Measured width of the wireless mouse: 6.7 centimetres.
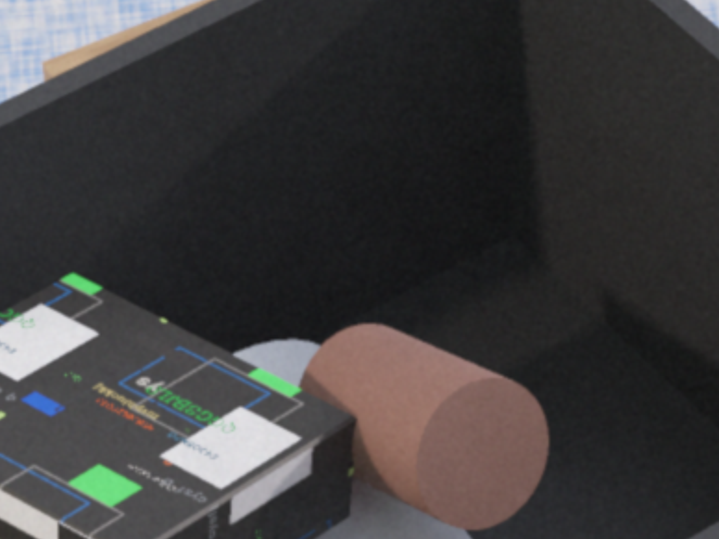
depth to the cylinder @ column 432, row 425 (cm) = 92.8
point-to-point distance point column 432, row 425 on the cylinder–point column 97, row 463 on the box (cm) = 7
